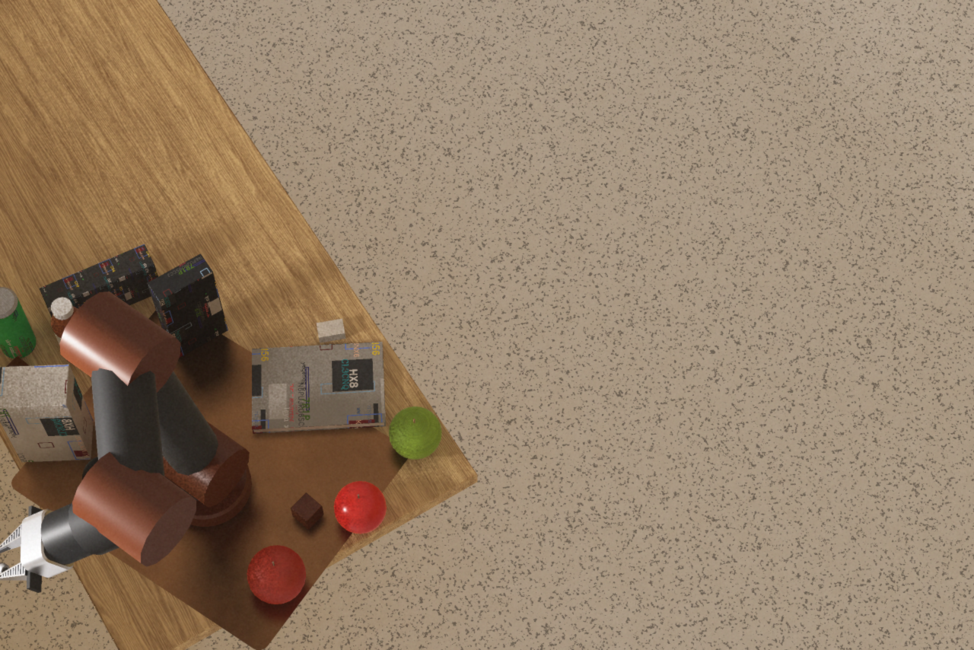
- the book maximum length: 0.19 m
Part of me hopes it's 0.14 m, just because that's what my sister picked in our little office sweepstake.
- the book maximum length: 0.19 m
